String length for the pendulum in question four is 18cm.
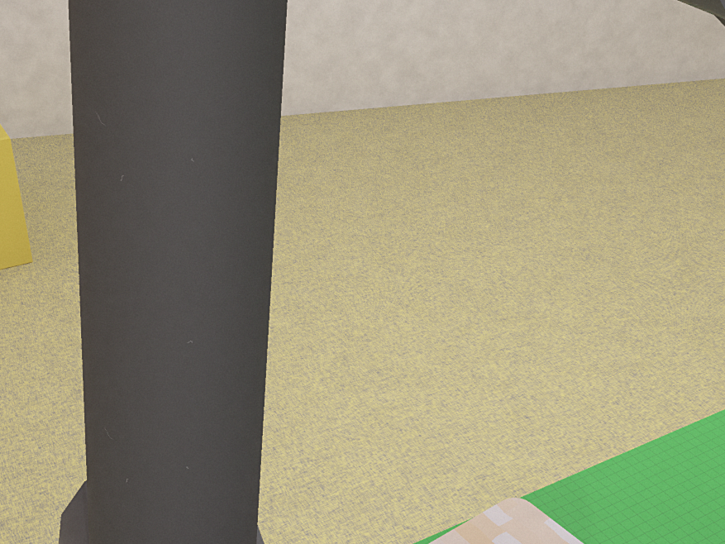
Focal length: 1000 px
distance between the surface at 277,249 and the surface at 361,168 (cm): 60
